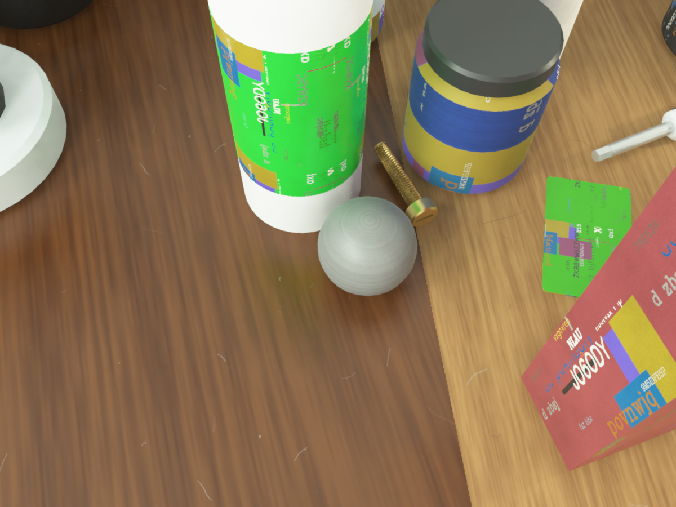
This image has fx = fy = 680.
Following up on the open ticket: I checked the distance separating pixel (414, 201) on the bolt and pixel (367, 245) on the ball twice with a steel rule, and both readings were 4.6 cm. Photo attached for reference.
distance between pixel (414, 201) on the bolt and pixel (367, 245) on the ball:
4.6 cm
